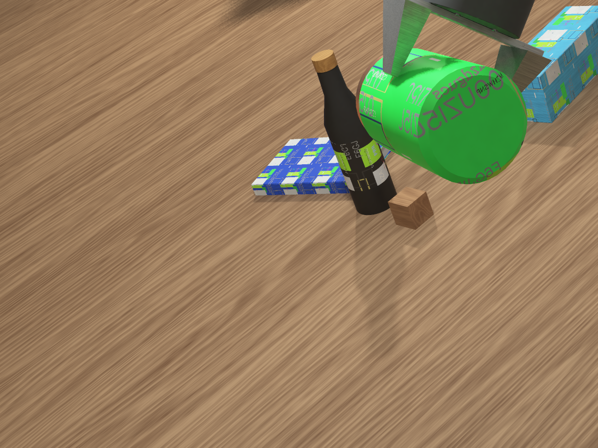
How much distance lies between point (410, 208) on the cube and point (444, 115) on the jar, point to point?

About 24.7 in.

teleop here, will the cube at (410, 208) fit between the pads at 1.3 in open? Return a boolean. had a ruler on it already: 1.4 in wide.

false

